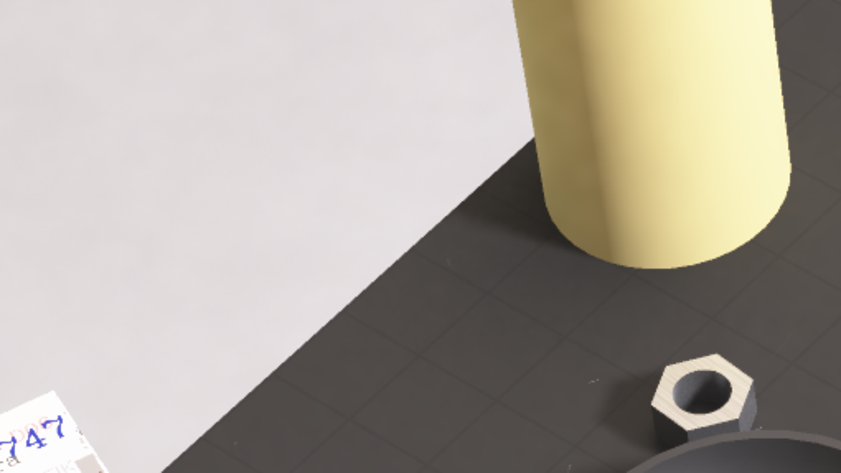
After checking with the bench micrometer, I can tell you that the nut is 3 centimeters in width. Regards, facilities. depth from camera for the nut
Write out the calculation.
Actual size = 3.0 cm (from the question)
Opposite edges: (652, 410), (753, 387)
Apparent size = sqrt((753 - 652)^2 + (410 - 387)^2) = 104 px
Focal length ≈ 6310 px
Distance from the camera = focal length * actual size / apparent size = 6310 * 3.0 / 104 = 182.0 cm
